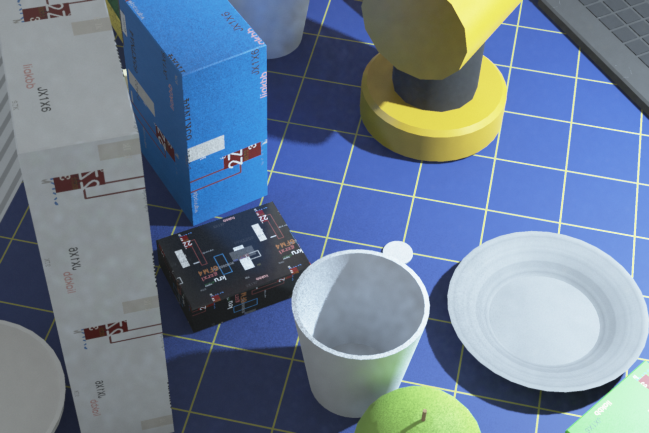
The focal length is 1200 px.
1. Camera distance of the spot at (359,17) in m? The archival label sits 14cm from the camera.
1.083 m
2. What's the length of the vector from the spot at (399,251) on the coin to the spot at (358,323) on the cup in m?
0.093 m
